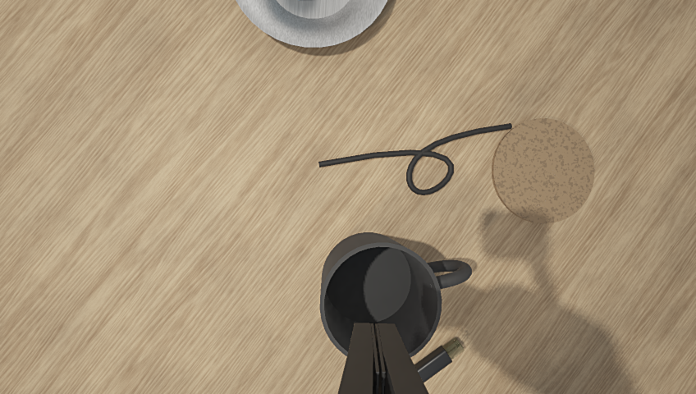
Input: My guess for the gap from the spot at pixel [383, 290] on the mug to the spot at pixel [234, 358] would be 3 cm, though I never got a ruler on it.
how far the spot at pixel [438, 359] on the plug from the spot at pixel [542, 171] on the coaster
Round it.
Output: 20 cm
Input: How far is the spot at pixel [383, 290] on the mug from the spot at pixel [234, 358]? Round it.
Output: 15 cm
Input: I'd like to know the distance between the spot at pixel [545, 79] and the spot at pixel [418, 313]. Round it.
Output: 25 cm
